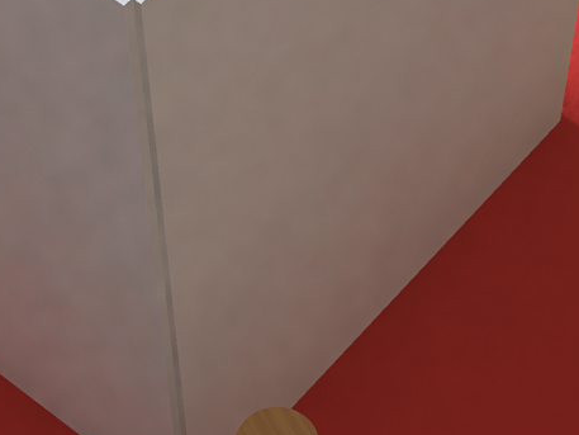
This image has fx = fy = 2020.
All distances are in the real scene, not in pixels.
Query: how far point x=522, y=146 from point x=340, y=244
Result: 178 mm.
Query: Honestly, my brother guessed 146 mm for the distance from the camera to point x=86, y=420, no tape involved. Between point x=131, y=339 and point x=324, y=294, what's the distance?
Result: 124 mm.
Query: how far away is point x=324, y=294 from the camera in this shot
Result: 947 mm.
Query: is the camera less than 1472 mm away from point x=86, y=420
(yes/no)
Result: Yes.
